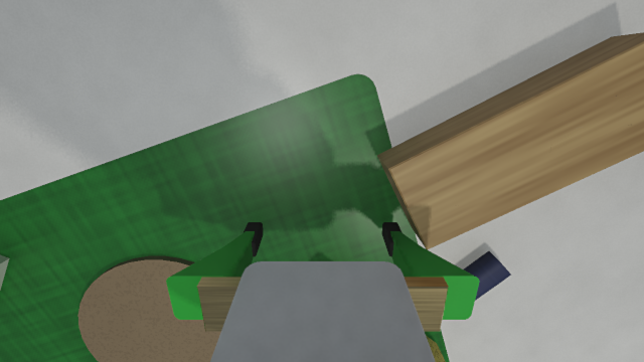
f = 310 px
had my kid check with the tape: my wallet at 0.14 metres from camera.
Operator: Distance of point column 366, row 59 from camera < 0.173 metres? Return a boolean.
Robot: true
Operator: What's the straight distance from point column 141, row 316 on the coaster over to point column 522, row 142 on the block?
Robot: 0.222 metres
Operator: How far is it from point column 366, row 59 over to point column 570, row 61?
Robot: 0.094 metres
